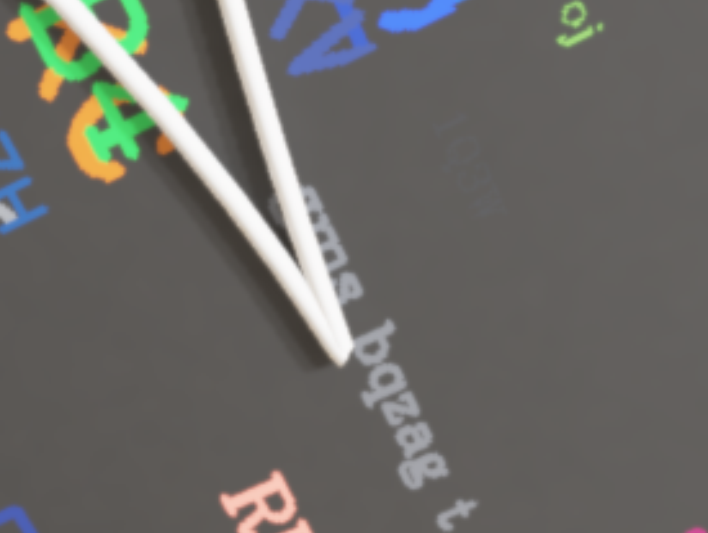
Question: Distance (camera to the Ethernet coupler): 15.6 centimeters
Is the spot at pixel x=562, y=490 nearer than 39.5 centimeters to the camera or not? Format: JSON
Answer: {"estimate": true}

